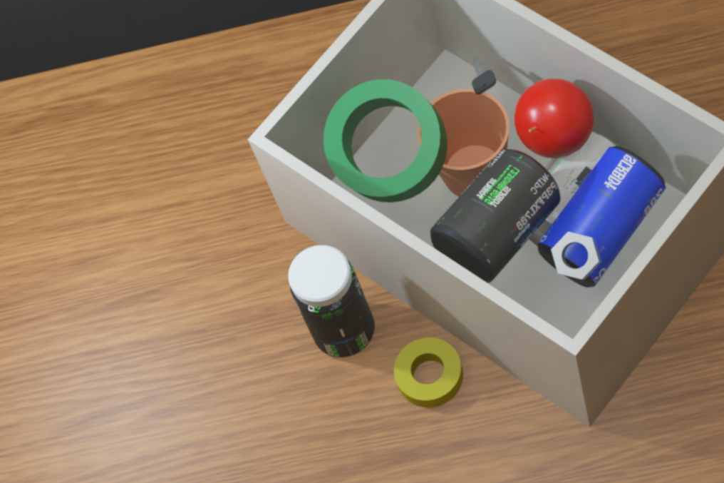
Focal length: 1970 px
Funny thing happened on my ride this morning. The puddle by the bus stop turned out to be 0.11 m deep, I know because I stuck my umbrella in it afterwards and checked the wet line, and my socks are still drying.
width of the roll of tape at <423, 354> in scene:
0.06 m
